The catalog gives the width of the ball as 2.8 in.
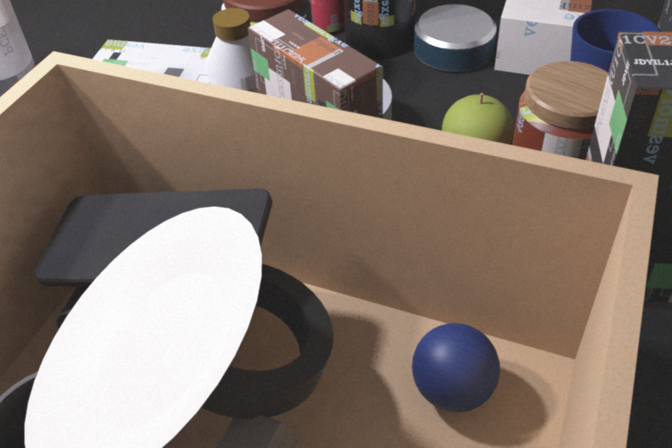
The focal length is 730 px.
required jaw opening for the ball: 2.8 in
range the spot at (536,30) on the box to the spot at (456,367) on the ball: 20.5 in
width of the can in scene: 4.2 in
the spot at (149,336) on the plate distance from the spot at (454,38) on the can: 24.1 in
